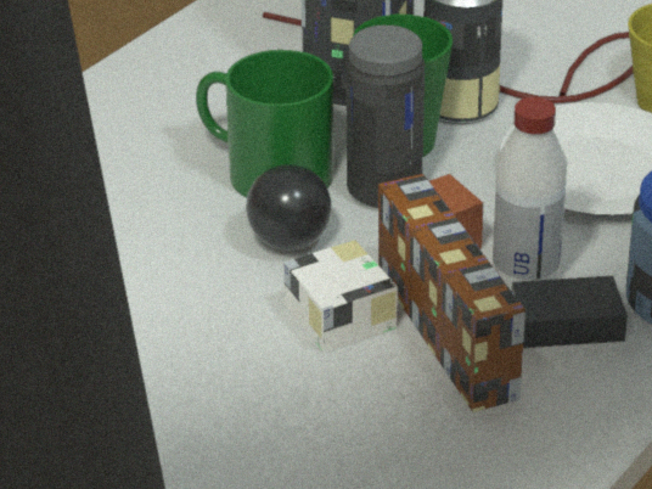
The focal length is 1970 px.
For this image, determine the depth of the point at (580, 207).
That's 1.55 meters.
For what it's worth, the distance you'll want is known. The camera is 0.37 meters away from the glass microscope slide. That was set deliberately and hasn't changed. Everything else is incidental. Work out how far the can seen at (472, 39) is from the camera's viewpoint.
Looks like 1.62 meters.
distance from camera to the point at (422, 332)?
It's about 1.44 meters away.
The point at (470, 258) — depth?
Roughly 1.39 meters from the viewpoint.
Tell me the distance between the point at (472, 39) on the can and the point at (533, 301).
Around 0.28 meters, point to point.
